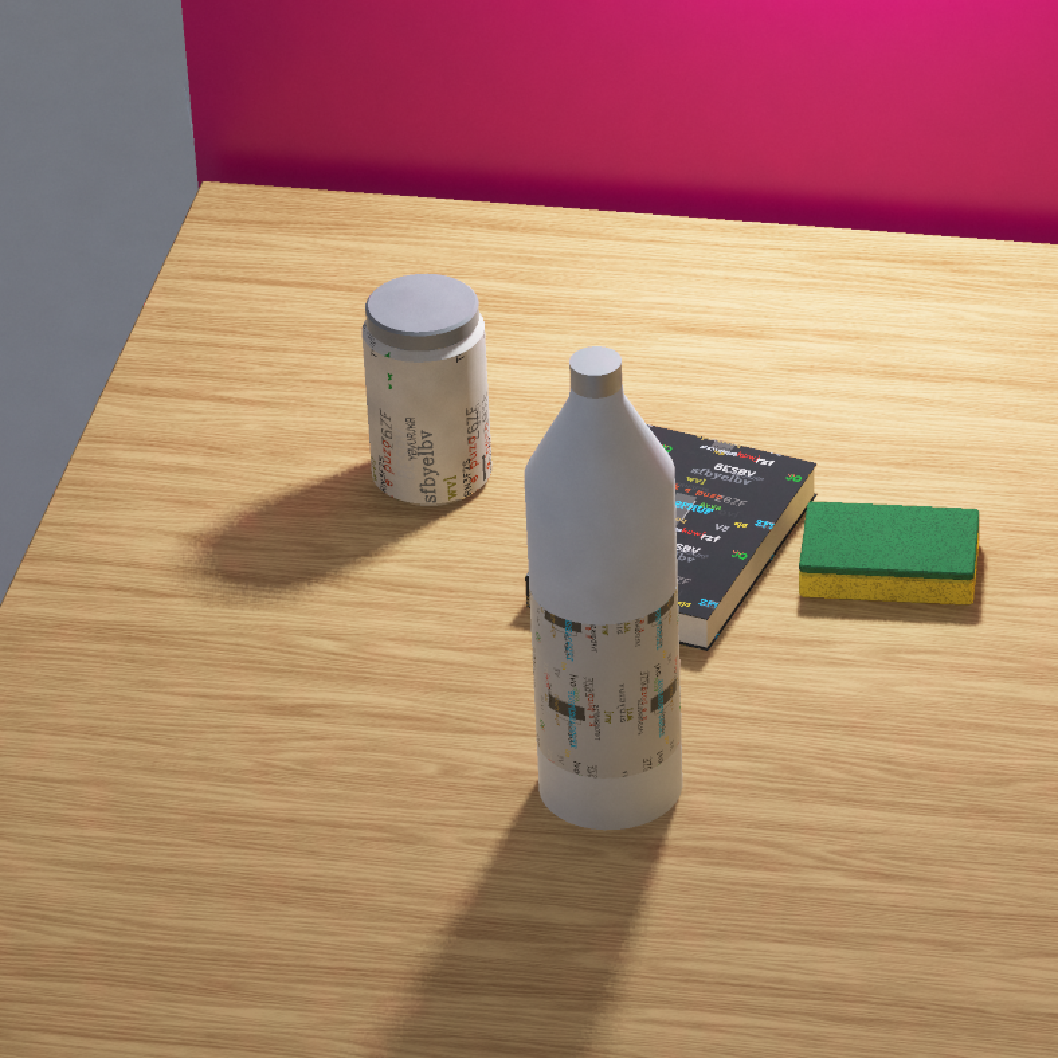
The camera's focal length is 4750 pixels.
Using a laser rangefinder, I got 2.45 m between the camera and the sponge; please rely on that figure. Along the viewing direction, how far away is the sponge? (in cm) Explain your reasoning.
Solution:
Depth = 245.0 cm, as given
No estimate is needed, so the answer is 245.0 cm.
